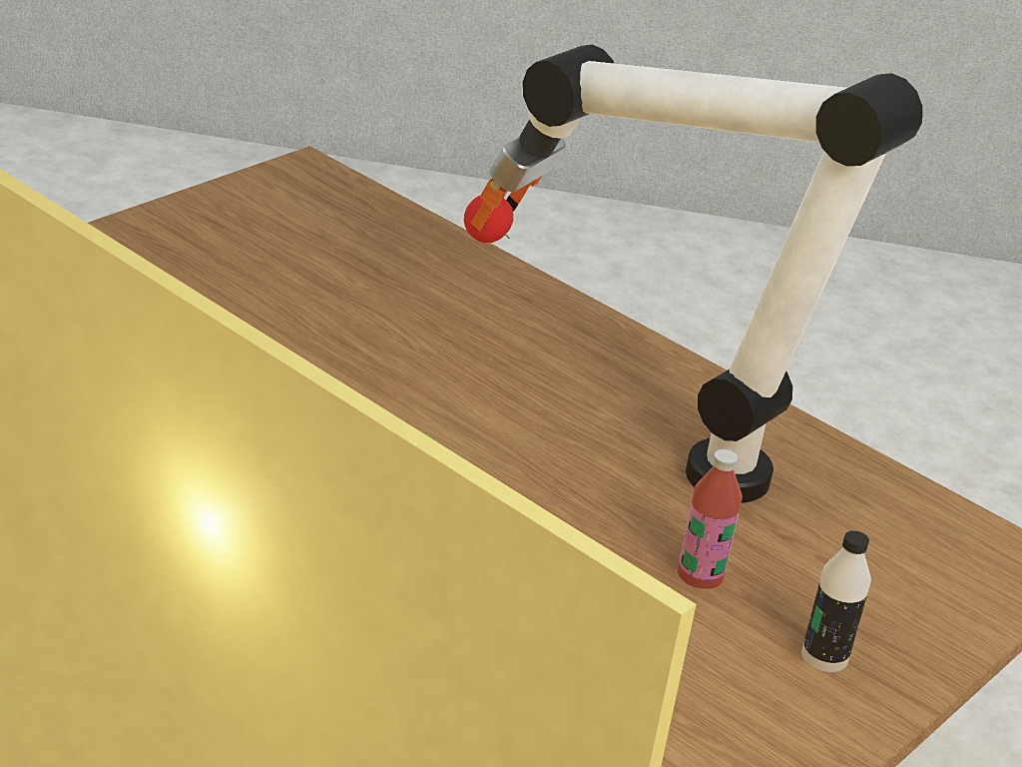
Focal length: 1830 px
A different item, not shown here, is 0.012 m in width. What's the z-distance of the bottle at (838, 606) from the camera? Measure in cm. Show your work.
Real span ≈ 5.8 cm
Edge pixels: (816, 594), (863, 607)
Apparent span = √((863 − 816)² + (607 − 594)²) = 49 px
Distance from the camera = focal length × real span ÷ apparent span = 1830 × 5.8 ÷ 49 = 216.6 cm
